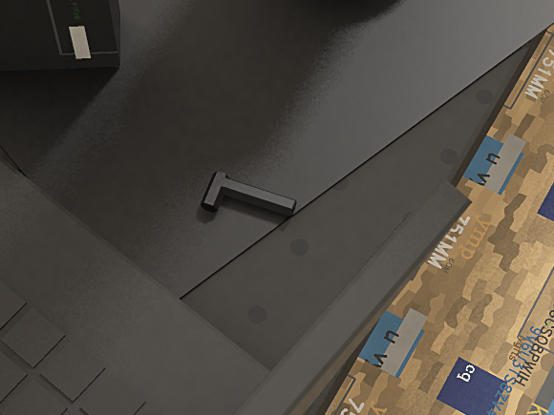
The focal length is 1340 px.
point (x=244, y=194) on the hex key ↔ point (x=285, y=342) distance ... 5.9 cm
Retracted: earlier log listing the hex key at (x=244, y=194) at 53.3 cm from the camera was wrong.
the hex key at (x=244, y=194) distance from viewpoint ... 50.4 cm
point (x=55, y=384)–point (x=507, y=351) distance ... 84.4 cm
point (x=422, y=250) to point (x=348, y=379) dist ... 98.3 cm
